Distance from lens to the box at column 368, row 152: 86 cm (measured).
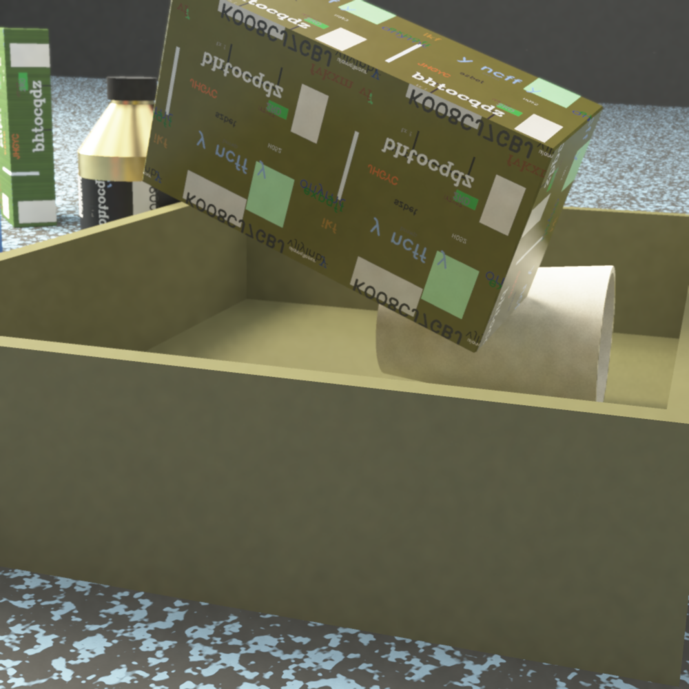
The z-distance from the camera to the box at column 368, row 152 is 86 cm.
